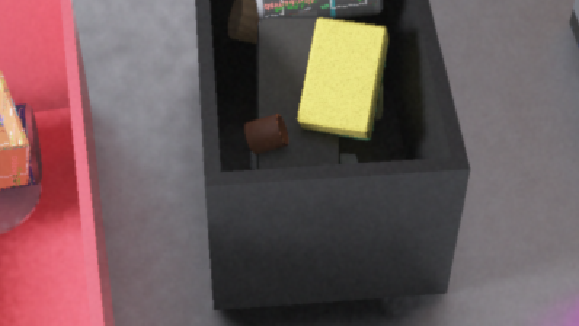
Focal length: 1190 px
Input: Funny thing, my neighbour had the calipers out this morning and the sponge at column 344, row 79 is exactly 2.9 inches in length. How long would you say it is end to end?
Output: The answer is 2.9 inches.
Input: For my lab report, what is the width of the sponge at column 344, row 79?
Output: 1.9 inches wide.
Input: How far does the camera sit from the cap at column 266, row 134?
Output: The depth is 30.2 inches.
